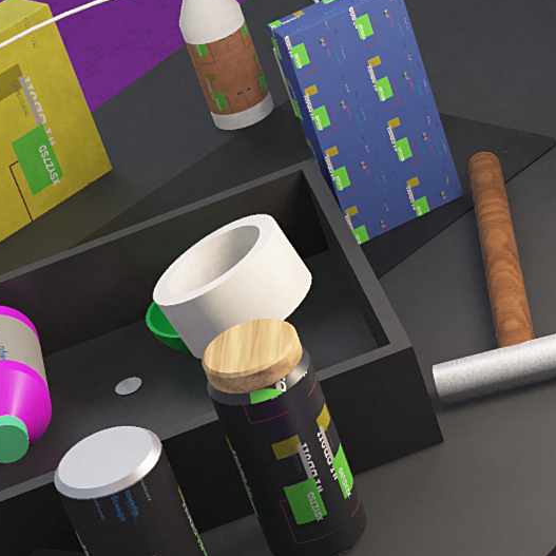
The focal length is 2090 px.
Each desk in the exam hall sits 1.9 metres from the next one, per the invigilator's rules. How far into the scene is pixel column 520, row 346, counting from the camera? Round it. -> Estimated at 1.4 metres.
